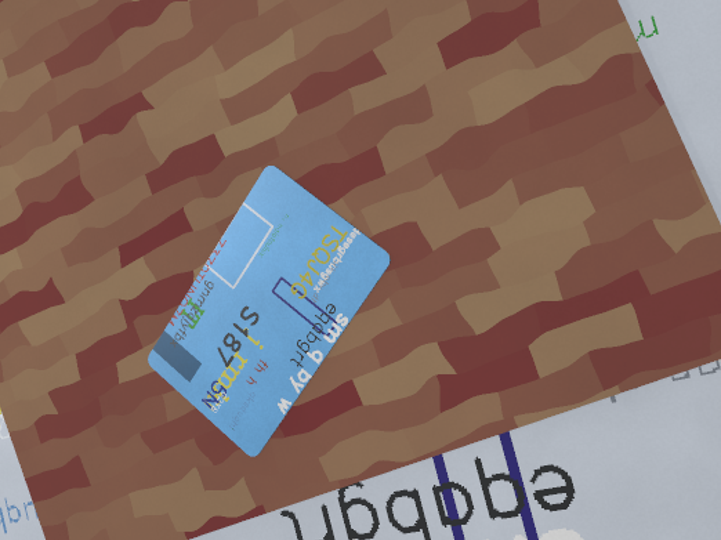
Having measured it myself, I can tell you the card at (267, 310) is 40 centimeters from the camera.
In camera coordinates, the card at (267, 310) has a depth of 40 centimeters.
